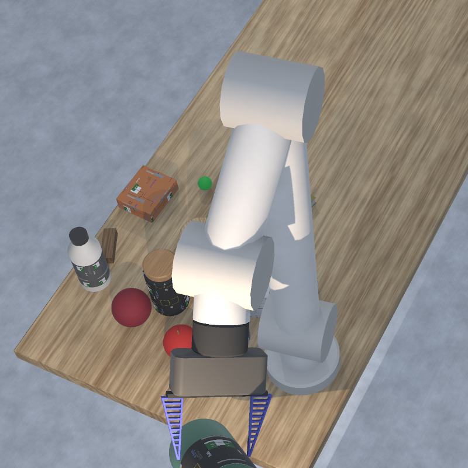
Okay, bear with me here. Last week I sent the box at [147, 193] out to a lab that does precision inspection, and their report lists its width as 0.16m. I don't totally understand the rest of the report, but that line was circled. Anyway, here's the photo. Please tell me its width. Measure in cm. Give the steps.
Actual size = 16.0 cm (as stated)
So the width is 16.0 cm.
